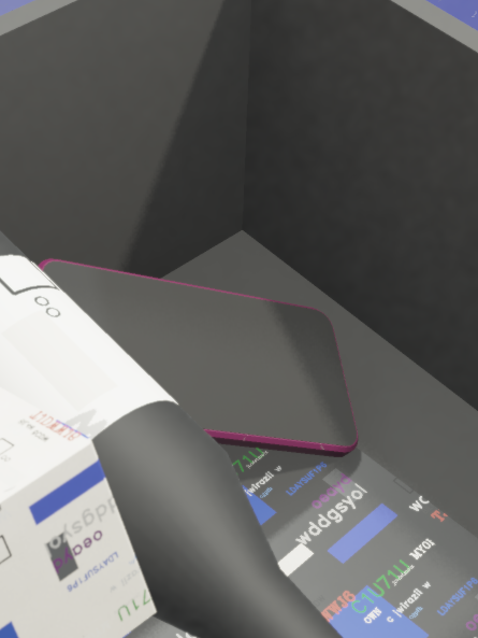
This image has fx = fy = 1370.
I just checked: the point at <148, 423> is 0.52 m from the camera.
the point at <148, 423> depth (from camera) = 0.52 m
